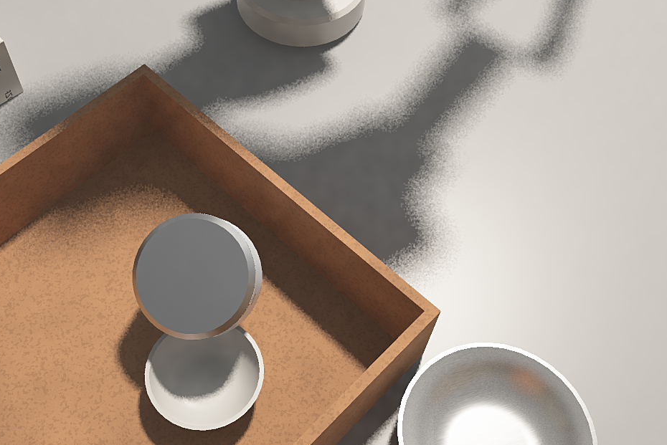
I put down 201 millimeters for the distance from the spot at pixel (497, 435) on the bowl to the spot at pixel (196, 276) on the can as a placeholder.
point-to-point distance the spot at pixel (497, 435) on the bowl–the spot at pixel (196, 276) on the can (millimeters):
235
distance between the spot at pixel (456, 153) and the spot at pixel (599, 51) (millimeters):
187
